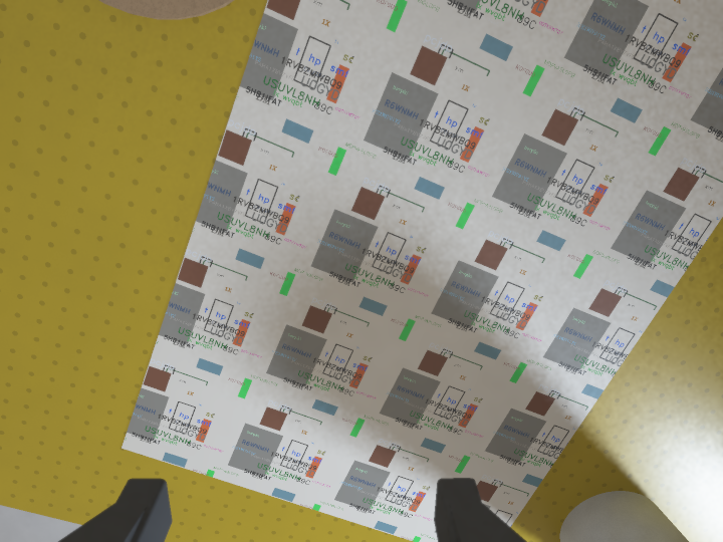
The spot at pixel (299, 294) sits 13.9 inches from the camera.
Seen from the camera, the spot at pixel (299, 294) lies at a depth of 13.9 inches.
